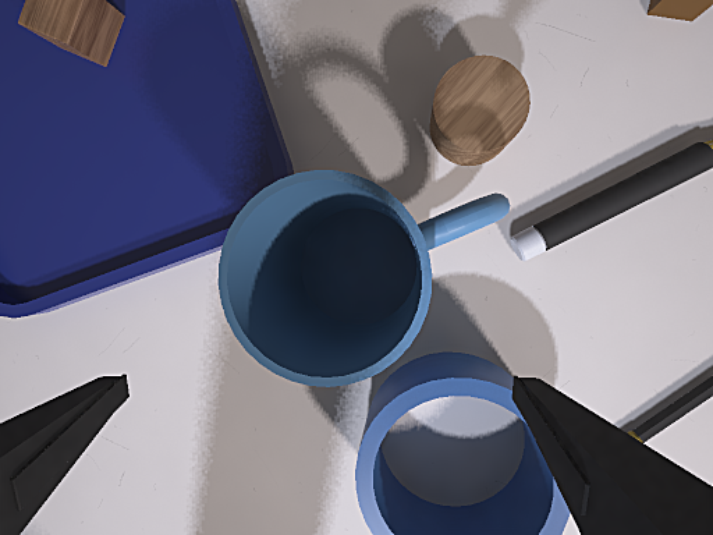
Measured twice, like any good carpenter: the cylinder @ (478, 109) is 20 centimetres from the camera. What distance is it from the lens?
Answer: 20 centimetres.
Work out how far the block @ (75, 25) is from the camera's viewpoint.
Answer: Around 22.5 centimetres.
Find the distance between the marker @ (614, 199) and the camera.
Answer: Around 21.6 centimetres.
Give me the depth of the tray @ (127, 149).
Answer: Around 25.5 centimetres.
